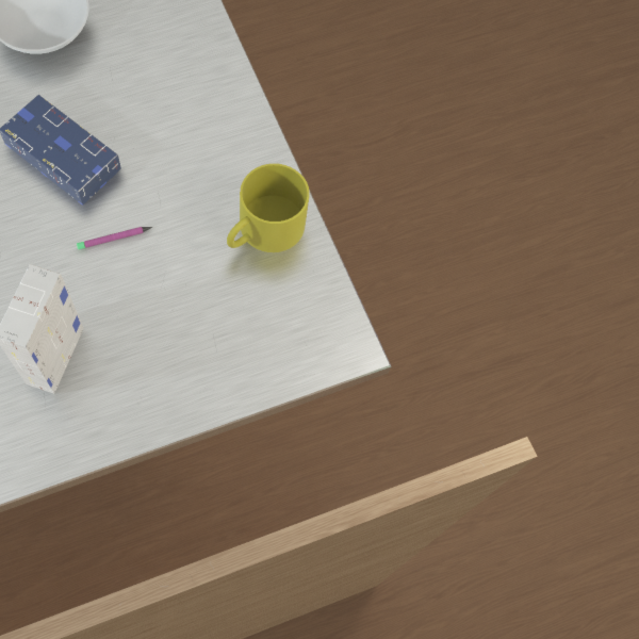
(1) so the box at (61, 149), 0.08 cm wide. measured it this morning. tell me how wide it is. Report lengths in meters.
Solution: That 0.08 cm doesn't fit this picture. I'd estimate 0.08m.
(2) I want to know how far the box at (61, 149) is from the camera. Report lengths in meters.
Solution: 1.24m
